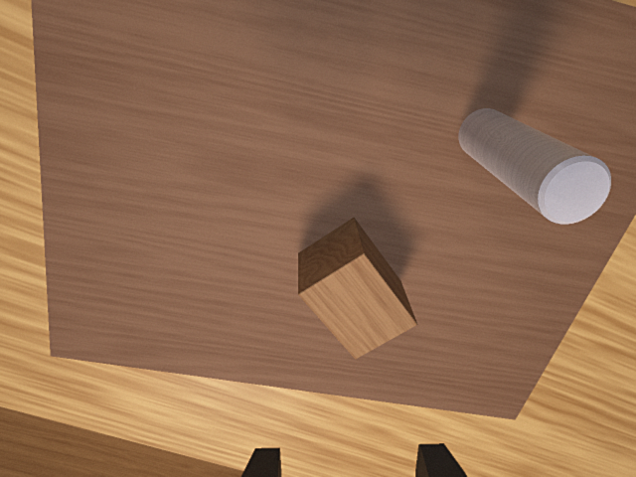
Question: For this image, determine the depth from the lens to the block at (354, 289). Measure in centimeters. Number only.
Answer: 20.4

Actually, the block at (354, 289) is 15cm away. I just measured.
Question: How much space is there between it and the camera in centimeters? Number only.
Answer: 15

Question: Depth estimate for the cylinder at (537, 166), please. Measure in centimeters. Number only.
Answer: 10.7

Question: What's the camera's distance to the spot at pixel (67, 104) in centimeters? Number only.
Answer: 14.8

